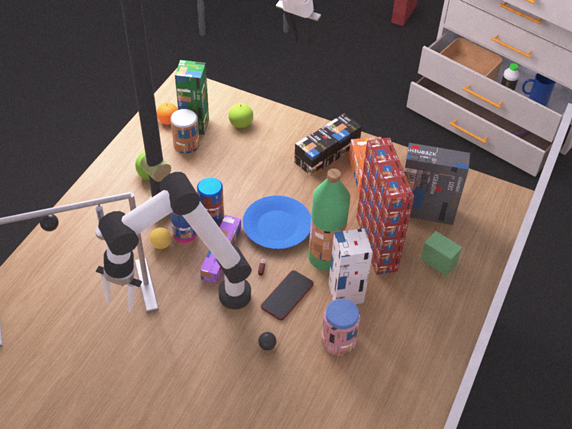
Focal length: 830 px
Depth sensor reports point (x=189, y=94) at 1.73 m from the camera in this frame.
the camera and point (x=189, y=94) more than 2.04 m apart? nope
